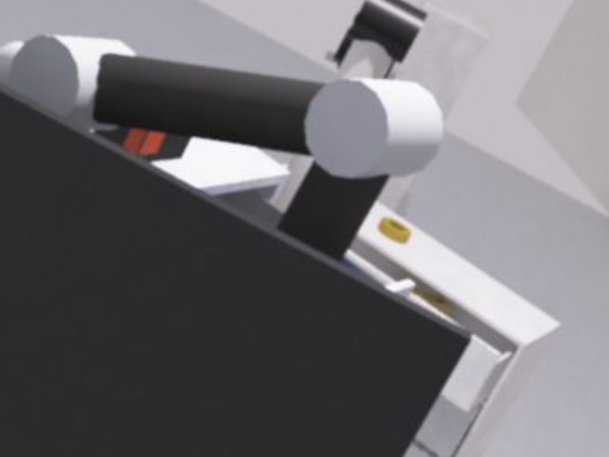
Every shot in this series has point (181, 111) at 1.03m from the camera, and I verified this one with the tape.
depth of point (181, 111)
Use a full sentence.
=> The camera sees point (181, 111) at a depth of 1.03m.
